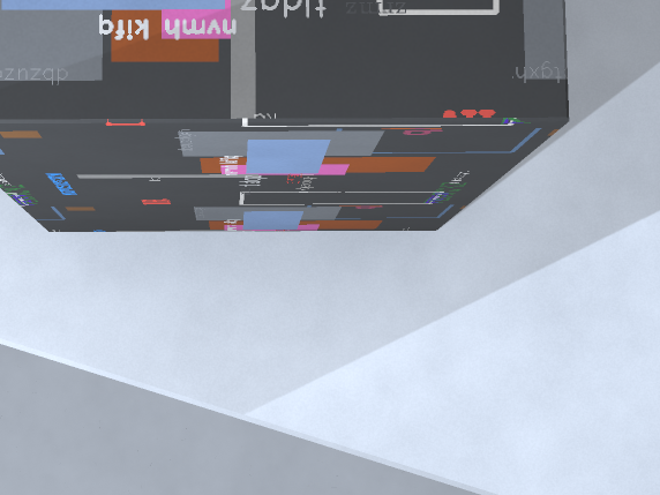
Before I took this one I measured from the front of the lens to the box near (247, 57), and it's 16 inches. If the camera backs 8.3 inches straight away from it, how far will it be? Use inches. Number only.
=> 24.3
